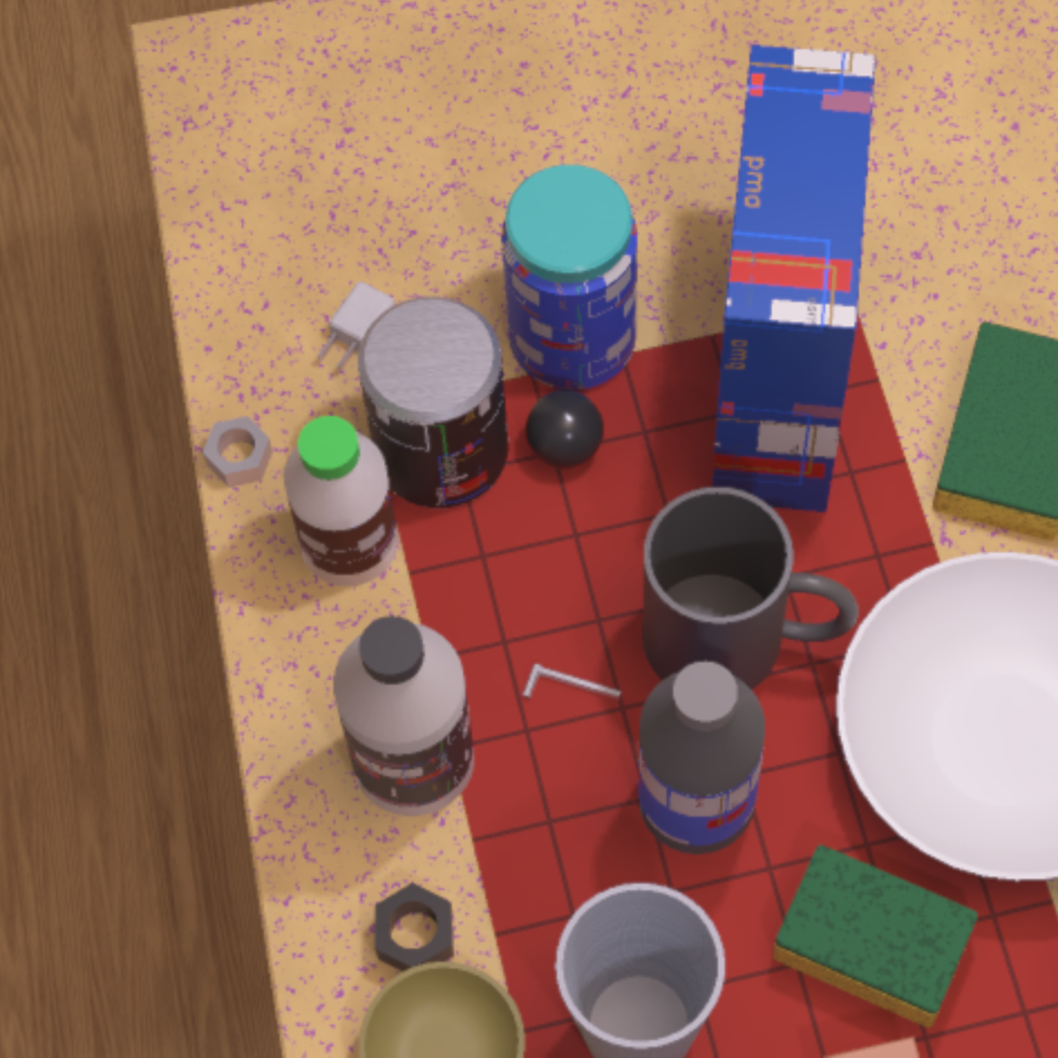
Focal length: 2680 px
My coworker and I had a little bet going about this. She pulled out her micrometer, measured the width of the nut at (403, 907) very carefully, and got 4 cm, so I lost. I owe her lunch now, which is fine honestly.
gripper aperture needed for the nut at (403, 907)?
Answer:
4 cm.
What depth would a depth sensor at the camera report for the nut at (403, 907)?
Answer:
About 138 cm.
